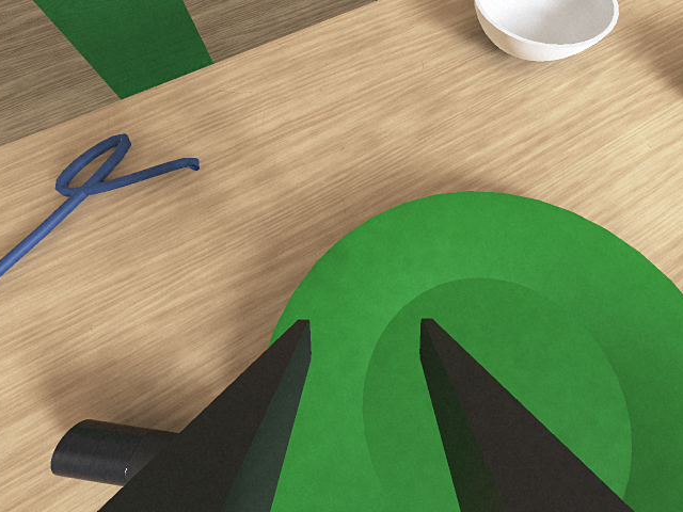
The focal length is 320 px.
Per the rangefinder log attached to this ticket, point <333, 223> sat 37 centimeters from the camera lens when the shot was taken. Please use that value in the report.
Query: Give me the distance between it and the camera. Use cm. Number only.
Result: 37
